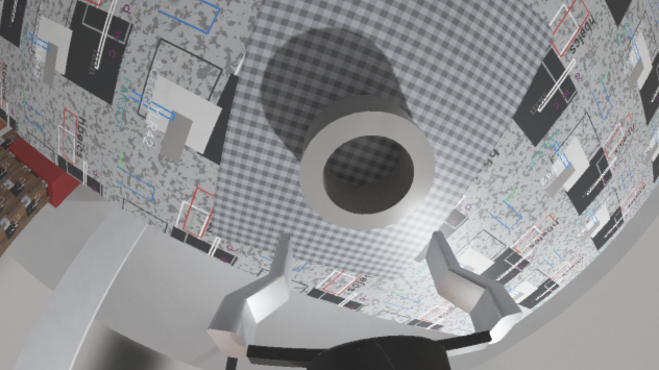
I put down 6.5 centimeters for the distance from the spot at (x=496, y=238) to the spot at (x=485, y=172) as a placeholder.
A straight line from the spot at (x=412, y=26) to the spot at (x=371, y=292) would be 35.4 centimeters long.
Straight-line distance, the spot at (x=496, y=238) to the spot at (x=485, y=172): 12.5 centimeters.
